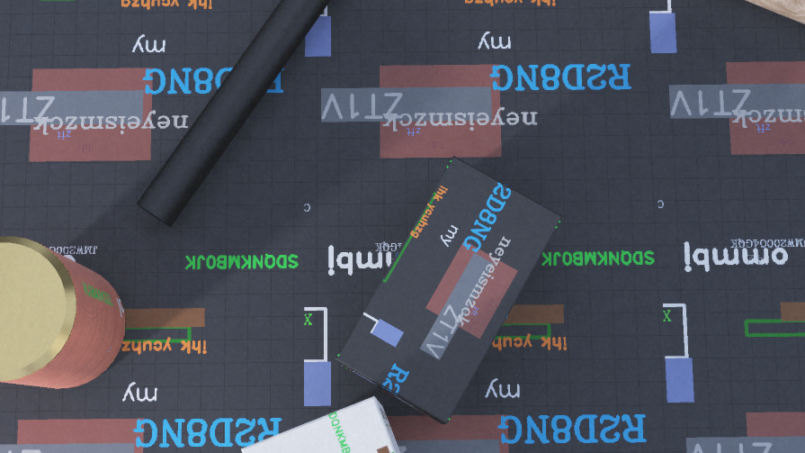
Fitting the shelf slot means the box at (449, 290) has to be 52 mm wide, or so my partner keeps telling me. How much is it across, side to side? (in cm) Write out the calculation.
Depth ≈ 59.7 cm
Opposite edges: (394, 259), (504, 321)
Apparent size = sqrt((504 - 394)^2 + (321 - 259)^2) = 126 px
Focal length ≈ 1110 px
Physical size = depth * apparent size / focal length = 59.7 * 126 / 1110 = 6.8 cm
